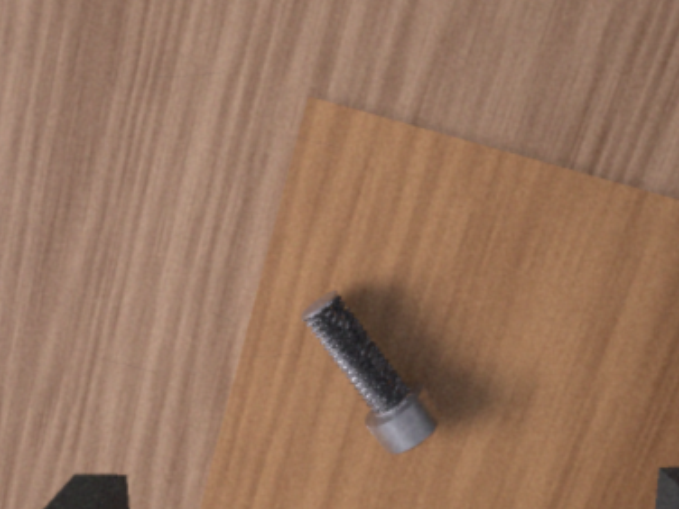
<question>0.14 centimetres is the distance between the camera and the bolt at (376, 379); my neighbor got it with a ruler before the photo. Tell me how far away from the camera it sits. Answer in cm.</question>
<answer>It looks closer to 25.5 centimetres, so I'd double-check that 0.14 centimetres.</answer>
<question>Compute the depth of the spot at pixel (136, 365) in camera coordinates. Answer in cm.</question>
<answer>27.4 centimetres or so.</answer>
